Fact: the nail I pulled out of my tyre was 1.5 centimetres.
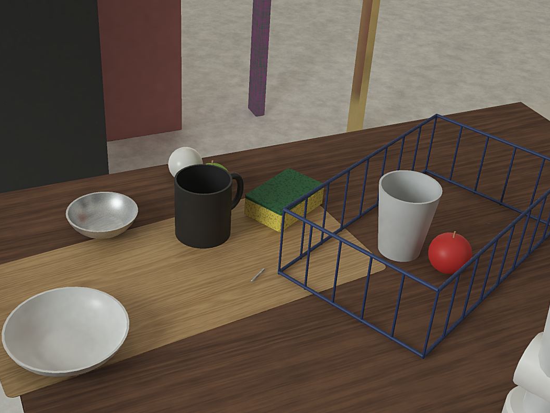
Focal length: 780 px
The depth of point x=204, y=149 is 312.7 centimetres.
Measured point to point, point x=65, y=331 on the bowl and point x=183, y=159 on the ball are 38.3 centimetres apart.
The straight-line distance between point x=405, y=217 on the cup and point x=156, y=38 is 209.1 centimetres.
